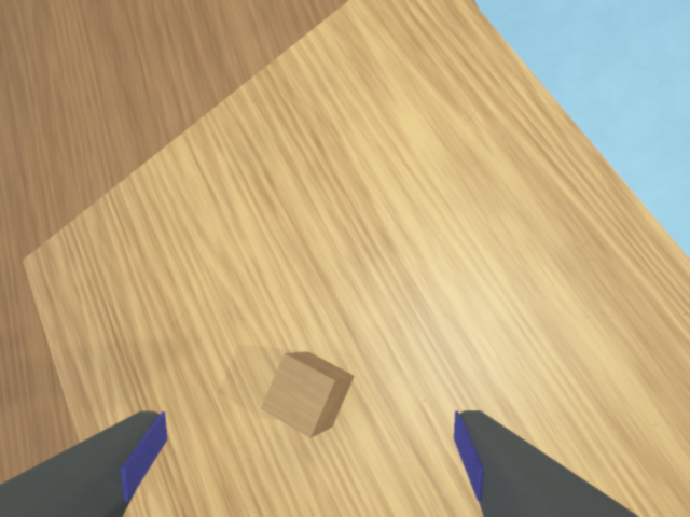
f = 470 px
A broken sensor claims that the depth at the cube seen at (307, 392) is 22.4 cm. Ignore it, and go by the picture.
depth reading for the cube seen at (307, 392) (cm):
25.3
